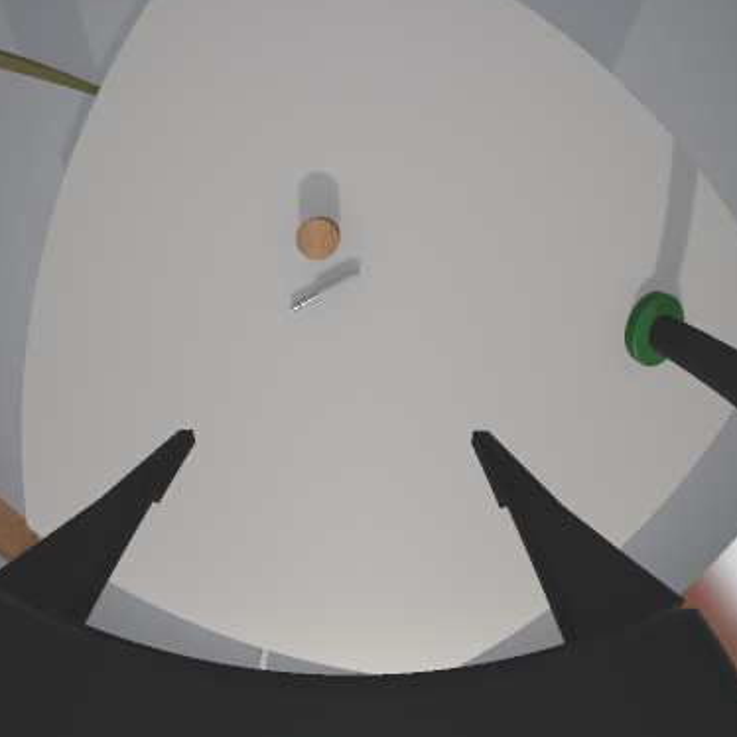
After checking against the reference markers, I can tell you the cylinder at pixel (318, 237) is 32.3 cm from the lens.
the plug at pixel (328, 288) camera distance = 36.3 cm.
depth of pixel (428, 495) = 49.4 cm.
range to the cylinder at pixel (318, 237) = 32.3 cm.
